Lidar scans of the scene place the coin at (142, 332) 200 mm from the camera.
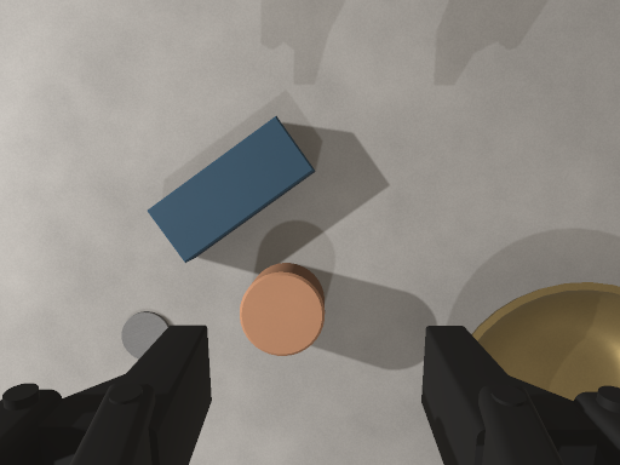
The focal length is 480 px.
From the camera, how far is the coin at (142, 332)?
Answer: 200 mm
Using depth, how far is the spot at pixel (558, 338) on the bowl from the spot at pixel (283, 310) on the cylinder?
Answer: Approx. 112 mm
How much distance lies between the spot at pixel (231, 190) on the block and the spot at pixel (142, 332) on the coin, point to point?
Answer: Approx. 73 mm
